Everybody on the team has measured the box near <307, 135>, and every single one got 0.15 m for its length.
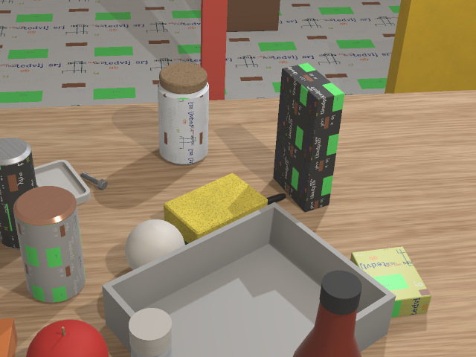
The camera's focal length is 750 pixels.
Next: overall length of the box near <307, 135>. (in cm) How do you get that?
Physical size ≈ 15.0 cm (from the question)
Answer: 15.0 cm
